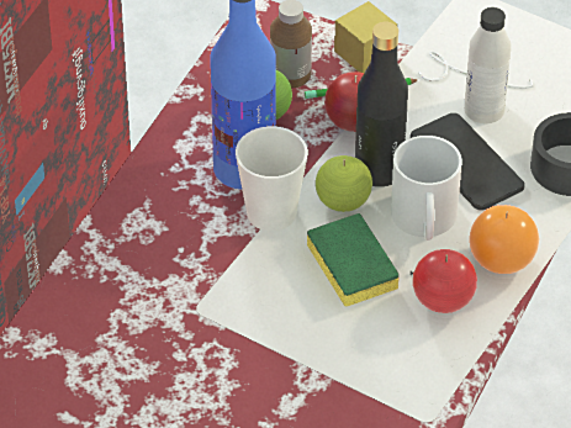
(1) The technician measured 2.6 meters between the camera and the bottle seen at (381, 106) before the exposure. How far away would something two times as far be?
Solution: 5.2 meters
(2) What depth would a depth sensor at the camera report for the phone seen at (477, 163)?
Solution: 2.71 meters
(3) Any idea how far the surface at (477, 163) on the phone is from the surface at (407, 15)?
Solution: 1.36 meters
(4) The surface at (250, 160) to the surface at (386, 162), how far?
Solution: 0.15 meters
